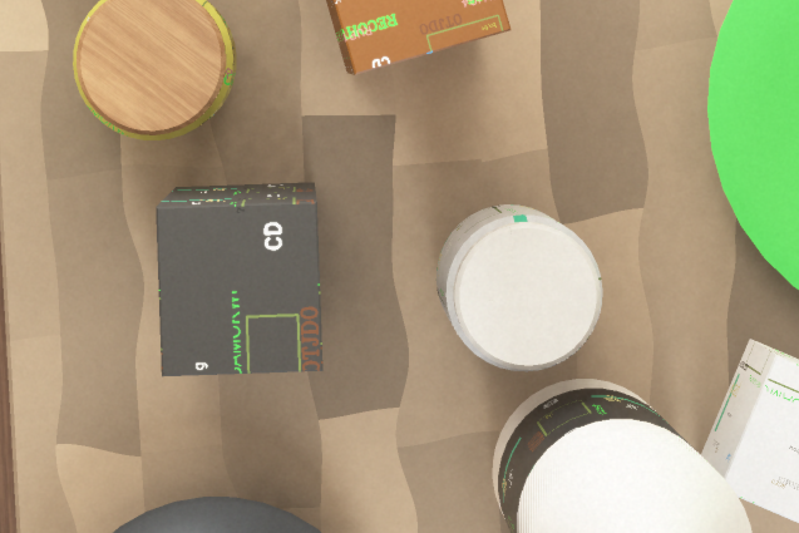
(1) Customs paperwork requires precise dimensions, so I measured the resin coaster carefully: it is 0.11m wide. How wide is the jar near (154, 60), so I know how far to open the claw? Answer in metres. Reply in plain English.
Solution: Edge to edge, the jar near (154, 60) spans 0.07m.
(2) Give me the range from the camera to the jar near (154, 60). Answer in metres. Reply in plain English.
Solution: The z-distance from the camera to the jar near (154, 60) is 1.27m.
